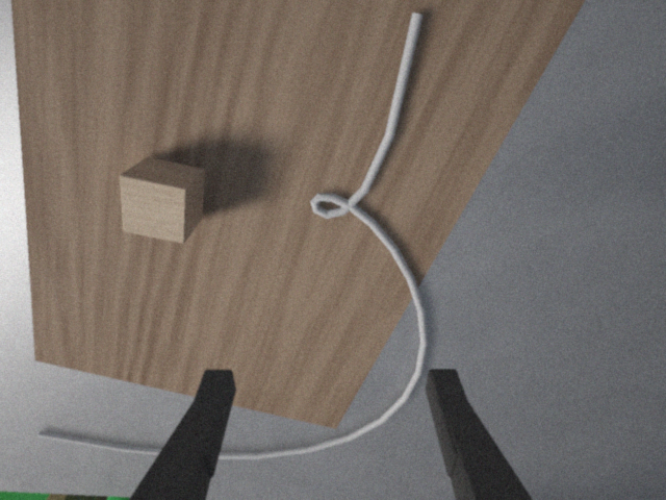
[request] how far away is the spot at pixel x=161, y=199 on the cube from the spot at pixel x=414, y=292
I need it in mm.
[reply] 151 mm.
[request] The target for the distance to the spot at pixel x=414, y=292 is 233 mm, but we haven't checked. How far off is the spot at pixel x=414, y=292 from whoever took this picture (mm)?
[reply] 230 mm.
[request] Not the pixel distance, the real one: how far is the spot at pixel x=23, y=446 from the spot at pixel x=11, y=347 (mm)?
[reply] 124 mm.
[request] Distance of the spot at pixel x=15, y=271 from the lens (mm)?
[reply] 229 mm.
